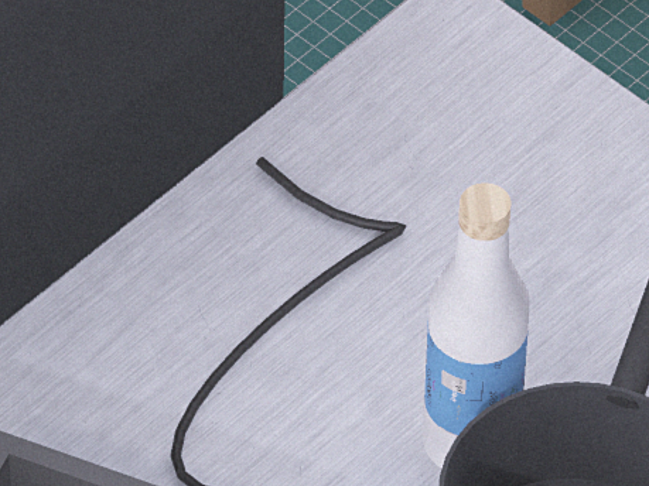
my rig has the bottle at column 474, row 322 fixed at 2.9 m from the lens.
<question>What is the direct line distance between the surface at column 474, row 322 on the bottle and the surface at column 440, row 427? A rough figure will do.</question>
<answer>A straight line from the surface at column 474, row 322 on the bottle to the surface at column 440, row 427 would be 0.1 m long.</answer>
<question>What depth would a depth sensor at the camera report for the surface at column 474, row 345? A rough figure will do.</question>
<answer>The surface at column 474, row 345 is at a depth of 2.9 m.</answer>
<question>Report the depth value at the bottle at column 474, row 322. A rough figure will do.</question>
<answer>Along the camera's viewing axis, the bottle at column 474, row 322 is 2.9 m out.</answer>
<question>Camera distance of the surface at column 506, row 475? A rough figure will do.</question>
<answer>Relative to the camera, the surface at column 506, row 475 sits at a depth of 3 m.</answer>
